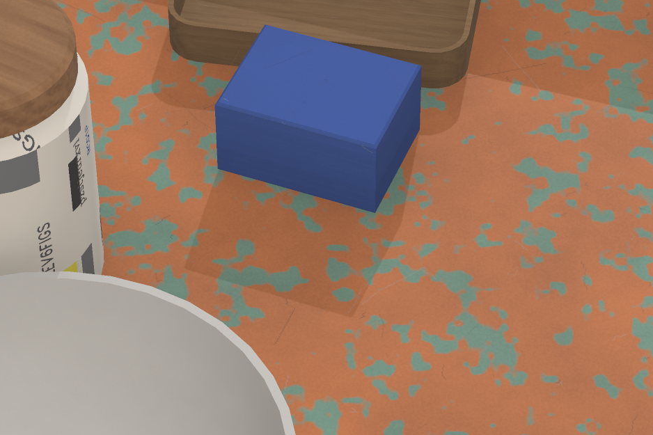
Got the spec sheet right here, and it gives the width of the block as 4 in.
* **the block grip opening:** 4 in.
